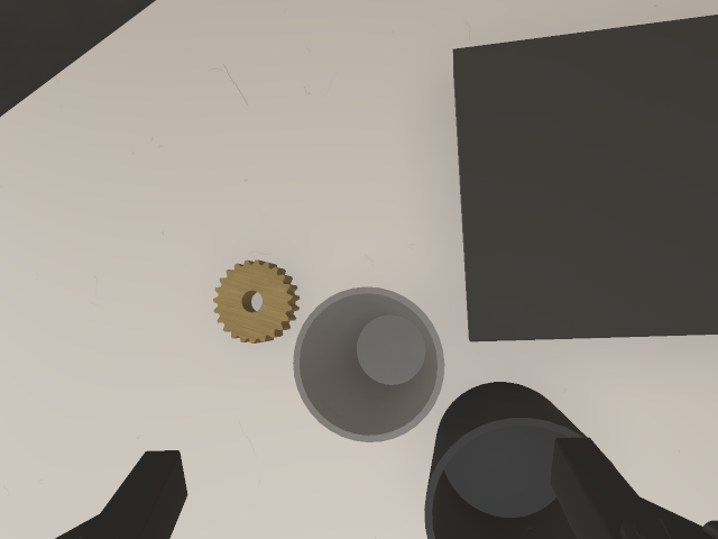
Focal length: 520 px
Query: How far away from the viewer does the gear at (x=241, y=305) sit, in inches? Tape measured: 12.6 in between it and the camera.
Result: 12.6 in
